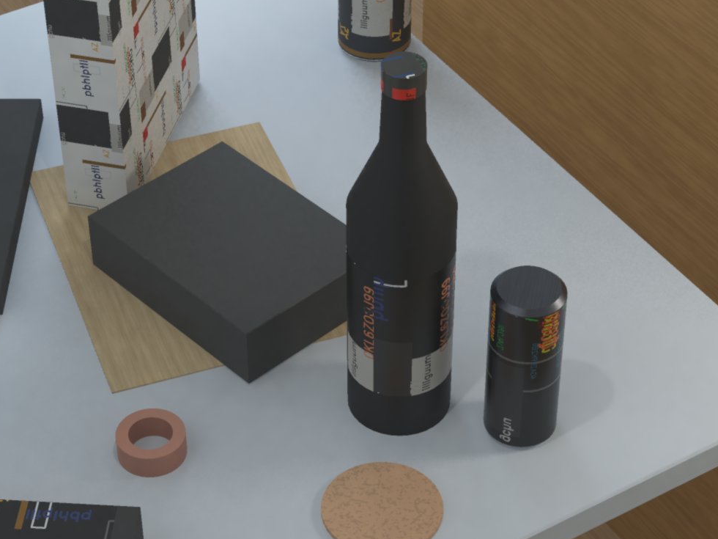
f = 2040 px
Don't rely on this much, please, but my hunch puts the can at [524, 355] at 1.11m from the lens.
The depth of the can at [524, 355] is 1.41m.
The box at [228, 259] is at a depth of 1.55m.
